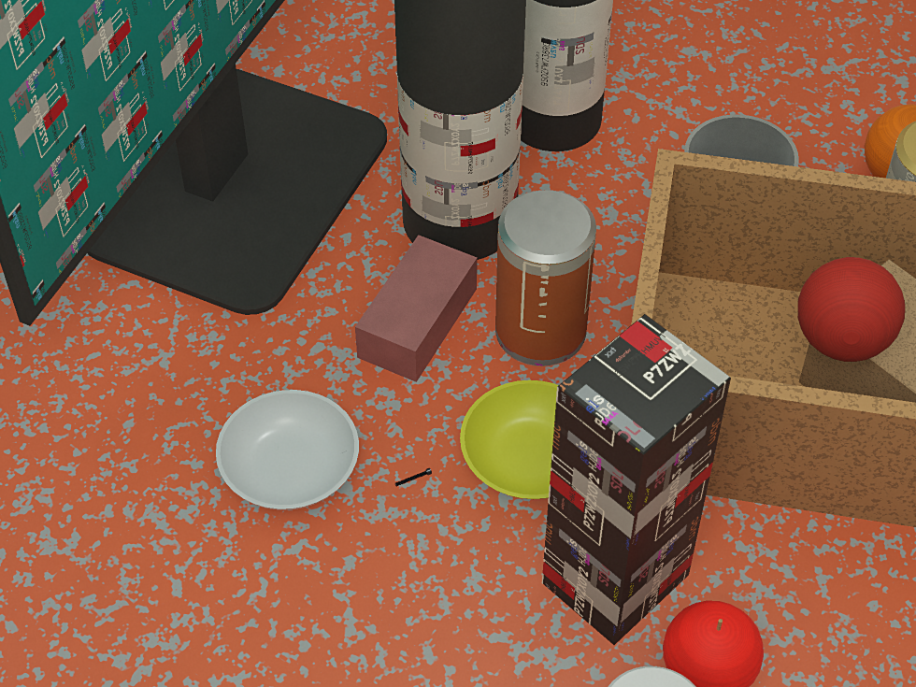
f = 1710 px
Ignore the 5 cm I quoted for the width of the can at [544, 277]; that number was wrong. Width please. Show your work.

Distance from the camera ≈ 116.6 cm
Edge pixels: (497, 275), (591, 280)
Span in pixels = √((591 - 497)² + (280 - 275)²) = 94 px
Real span = distance from the camera × span in pixels / focal length = 116.6 × 94 / 1710 = 6.4 cm
